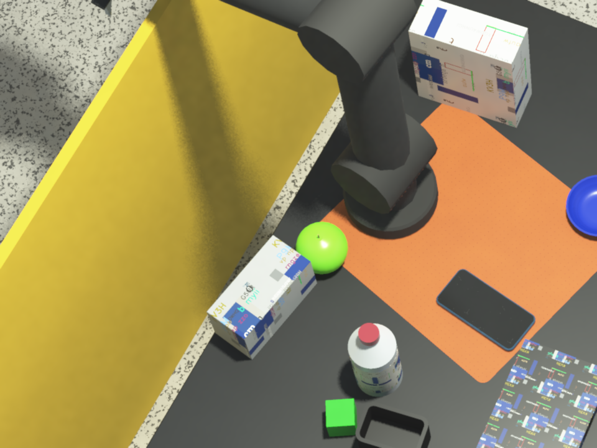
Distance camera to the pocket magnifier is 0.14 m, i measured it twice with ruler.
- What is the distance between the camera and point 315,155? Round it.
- 4.1 m
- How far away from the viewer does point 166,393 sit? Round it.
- 3.9 m
